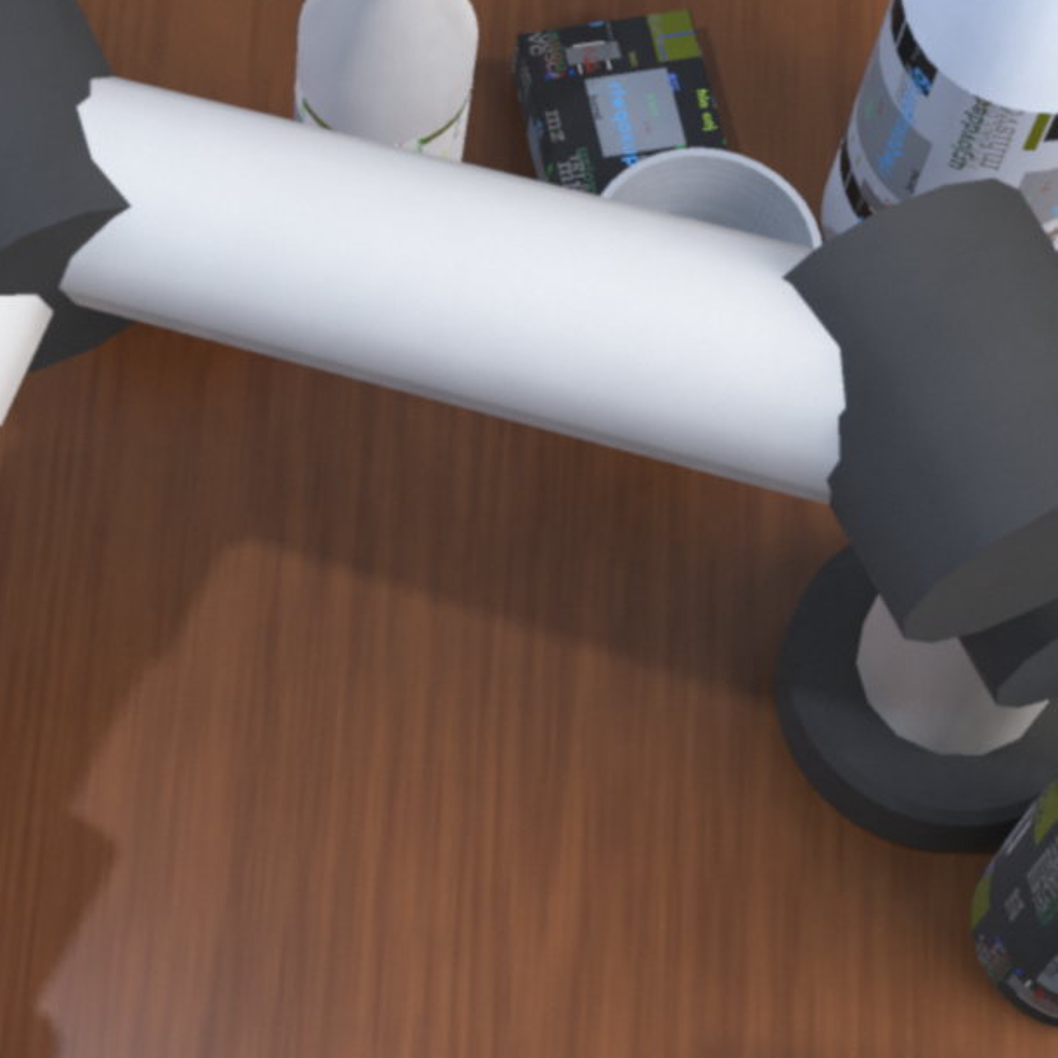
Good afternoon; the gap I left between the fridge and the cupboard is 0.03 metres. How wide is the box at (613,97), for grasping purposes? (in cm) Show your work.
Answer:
Depth ≈ 120.9 cm
Edges: (526, 122), (707, 79)
Span in the image = √((707 − 526)² + (122 − 79)²) = 186 px
Focal length ≈ 3260 px
Actual span = depth × span in the image ÷ focal length = 120.9 × 186 ÷ 3260 = 6.9 cm
